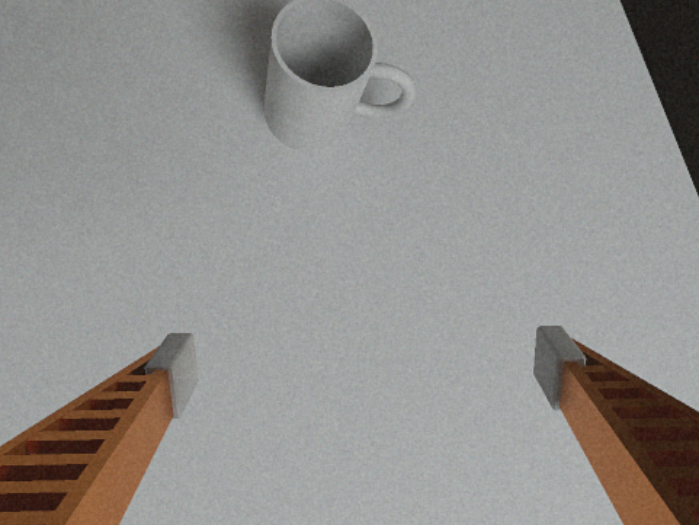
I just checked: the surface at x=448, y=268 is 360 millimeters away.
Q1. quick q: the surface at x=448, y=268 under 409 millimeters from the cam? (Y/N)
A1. Y

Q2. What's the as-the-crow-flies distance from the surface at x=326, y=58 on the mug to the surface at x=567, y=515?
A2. 292 millimeters

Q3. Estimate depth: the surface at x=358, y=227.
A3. 355 millimeters

